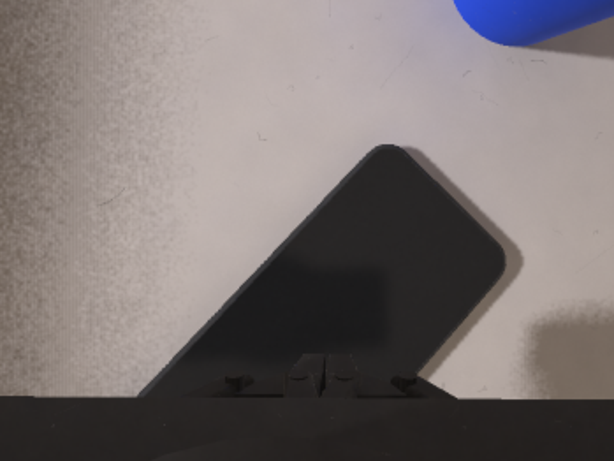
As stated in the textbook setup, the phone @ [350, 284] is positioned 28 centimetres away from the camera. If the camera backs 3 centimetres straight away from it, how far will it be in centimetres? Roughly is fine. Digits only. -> 31
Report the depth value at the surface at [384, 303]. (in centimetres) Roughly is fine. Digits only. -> 28
